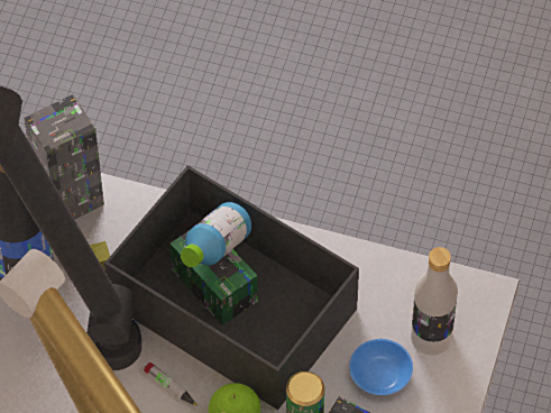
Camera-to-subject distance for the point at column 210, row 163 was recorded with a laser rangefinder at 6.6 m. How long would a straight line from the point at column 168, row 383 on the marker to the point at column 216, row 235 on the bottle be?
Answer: 0.3 m
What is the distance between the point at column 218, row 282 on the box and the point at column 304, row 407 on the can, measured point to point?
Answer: 0.4 m
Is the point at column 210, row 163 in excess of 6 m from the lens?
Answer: yes
